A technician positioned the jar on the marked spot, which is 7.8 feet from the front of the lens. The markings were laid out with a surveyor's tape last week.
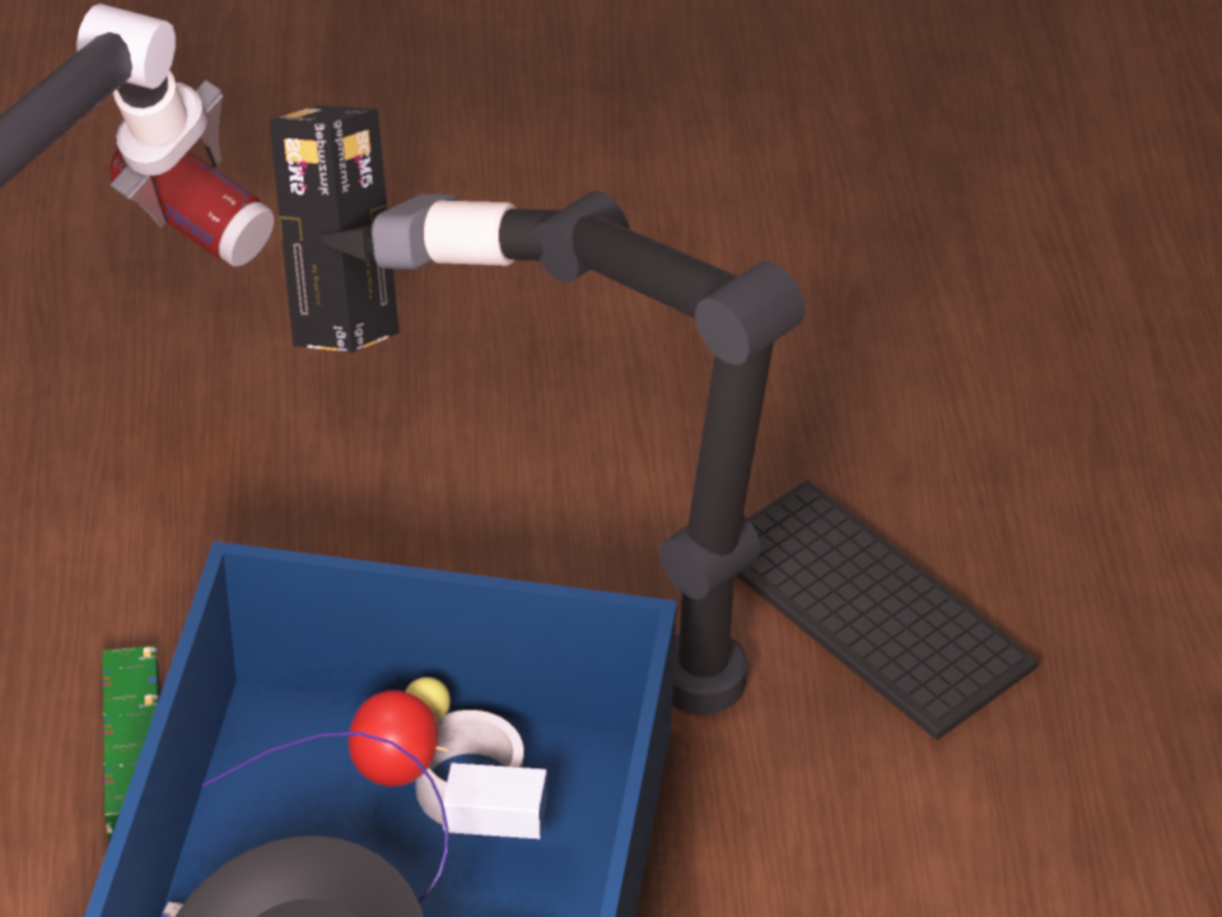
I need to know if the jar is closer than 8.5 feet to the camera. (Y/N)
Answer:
Y
